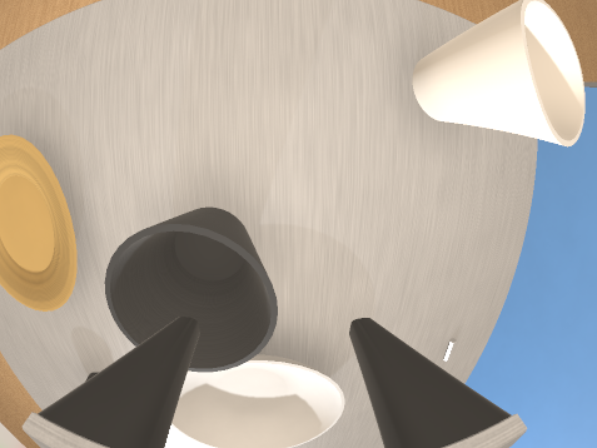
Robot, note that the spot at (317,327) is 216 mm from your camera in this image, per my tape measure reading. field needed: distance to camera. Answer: 216 mm
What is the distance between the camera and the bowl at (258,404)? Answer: 235 mm
